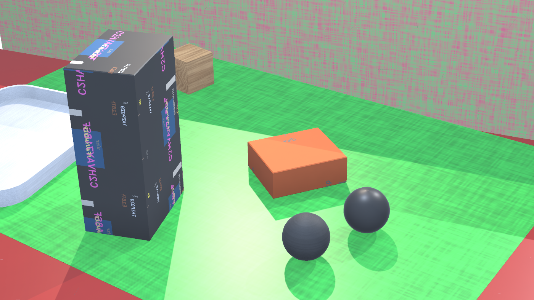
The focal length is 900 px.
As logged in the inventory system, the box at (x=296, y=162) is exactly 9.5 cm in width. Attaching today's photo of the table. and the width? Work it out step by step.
True size = 9.5 cm, as given
Answer: 9.5 cm
